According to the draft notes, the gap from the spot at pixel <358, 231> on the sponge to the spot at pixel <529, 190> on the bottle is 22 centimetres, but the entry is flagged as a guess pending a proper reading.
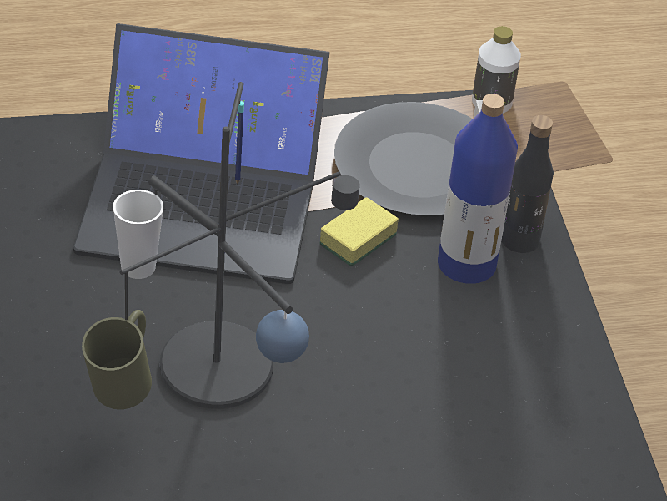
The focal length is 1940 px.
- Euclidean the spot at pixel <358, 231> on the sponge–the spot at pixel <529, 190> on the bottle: 26 centimetres
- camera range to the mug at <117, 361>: 253 centimetres
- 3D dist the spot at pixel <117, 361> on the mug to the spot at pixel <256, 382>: 22 centimetres
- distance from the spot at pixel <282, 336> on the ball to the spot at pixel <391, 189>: 63 centimetres
